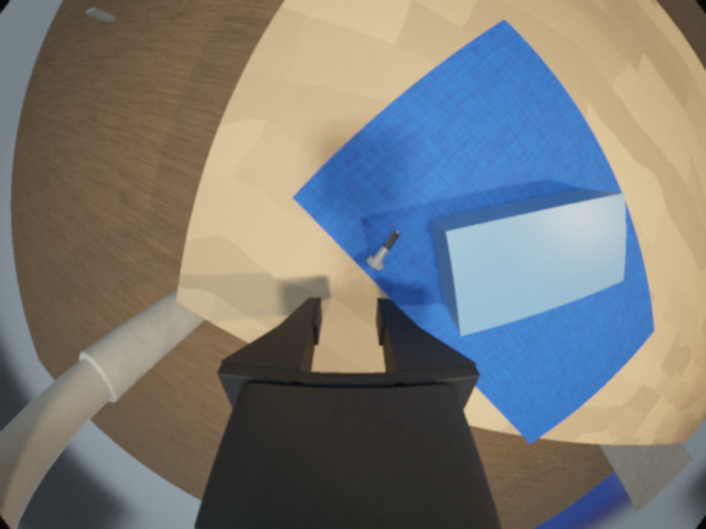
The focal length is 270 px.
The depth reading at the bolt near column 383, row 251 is 6 inches.
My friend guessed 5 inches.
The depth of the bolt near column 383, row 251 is 6 inches.
